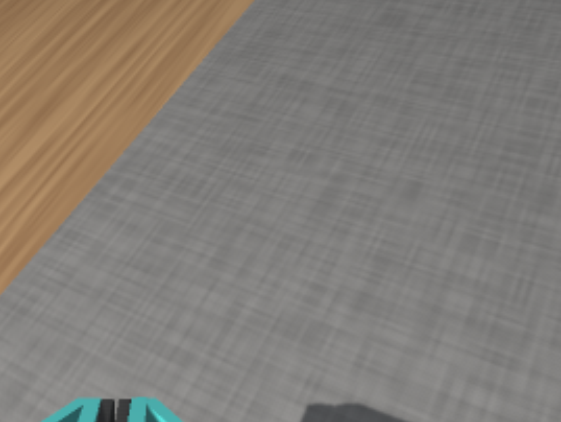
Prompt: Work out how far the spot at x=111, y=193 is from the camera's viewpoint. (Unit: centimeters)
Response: ~27.2 cm

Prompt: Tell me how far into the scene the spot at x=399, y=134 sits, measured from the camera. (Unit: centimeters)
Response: ~28.2 cm

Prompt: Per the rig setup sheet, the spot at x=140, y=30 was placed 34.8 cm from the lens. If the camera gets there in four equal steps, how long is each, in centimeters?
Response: 8.7 cm

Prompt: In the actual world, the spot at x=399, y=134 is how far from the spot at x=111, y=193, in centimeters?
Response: ~11.3 cm

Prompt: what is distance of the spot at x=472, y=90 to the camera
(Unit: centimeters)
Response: ~29.6 cm

